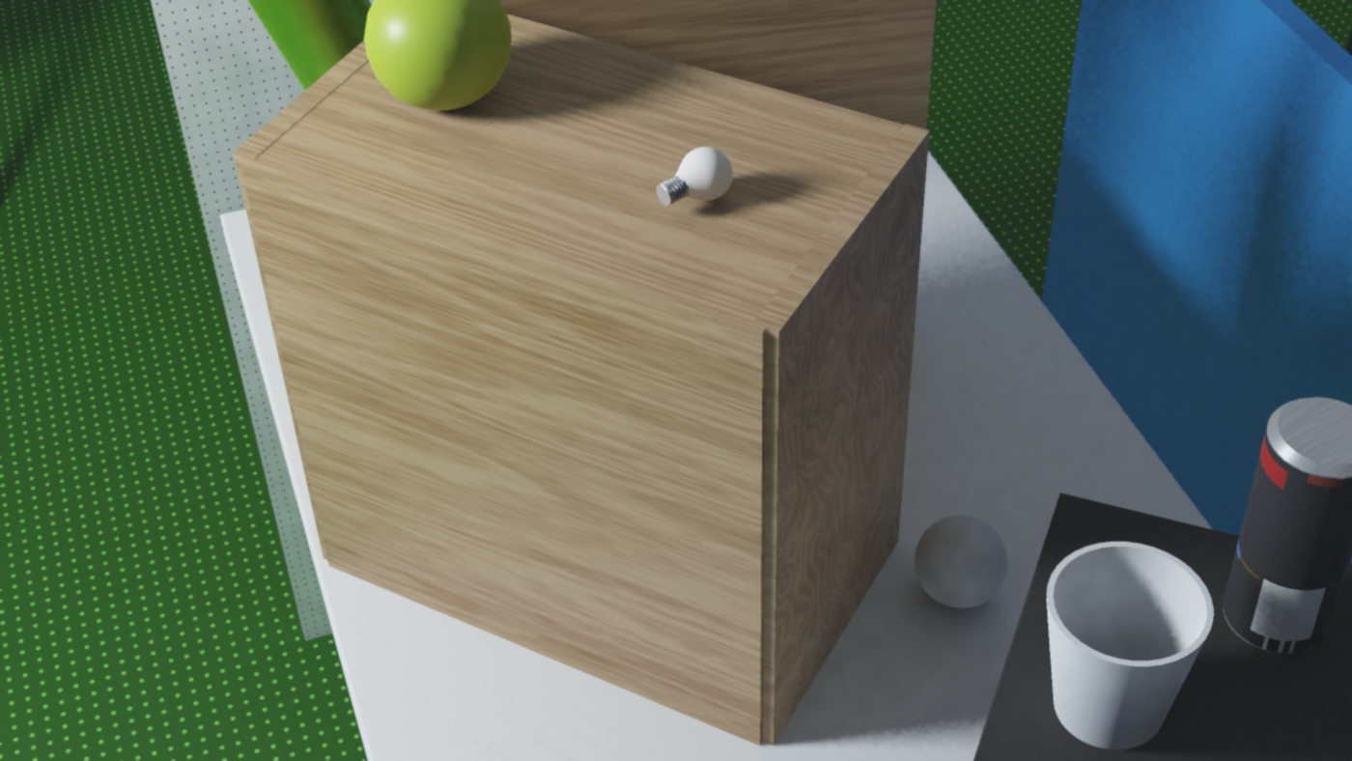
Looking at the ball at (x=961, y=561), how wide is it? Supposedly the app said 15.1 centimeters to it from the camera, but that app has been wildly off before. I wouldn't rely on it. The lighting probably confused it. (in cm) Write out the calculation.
Depth ~ 116.6 cm
Edge pixels: (915, 561), (1007, 561)
Span in pixels = 1007 - 915 = 92 px
Focal length ~ 1940 px
Actual span = depth * span in pixels / focal length = 116.6 * 92 / 1940 = 5.5 cm
